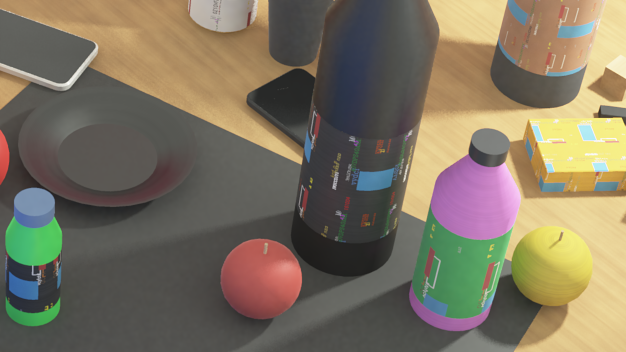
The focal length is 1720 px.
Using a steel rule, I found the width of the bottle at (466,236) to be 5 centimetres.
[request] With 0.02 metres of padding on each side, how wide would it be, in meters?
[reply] 0.09
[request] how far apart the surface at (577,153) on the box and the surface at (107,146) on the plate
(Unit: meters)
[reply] 0.31
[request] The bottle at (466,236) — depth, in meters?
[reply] 1
